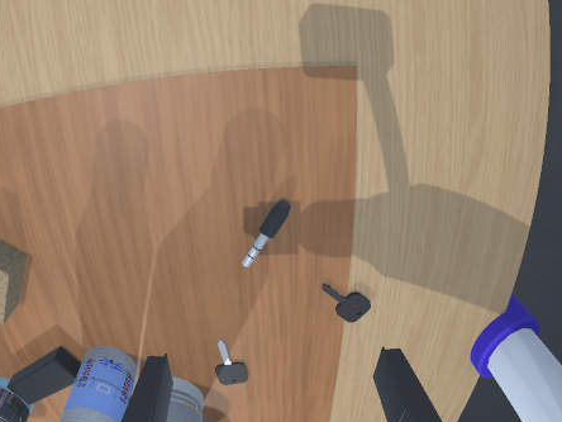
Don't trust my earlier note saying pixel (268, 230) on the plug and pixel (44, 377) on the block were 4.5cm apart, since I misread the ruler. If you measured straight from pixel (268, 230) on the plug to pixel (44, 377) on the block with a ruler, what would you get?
Looks like 25.8cm.
